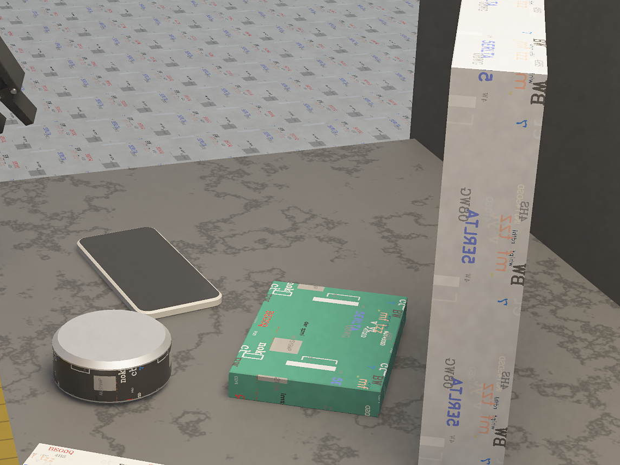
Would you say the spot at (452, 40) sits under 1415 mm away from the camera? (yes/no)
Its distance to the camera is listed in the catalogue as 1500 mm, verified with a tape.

no

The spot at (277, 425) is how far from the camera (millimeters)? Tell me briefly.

1054 mm.

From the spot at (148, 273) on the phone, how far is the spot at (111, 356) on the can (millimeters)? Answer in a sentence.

I get 204 mm.

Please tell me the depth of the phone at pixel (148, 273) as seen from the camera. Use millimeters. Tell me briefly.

1258 mm.

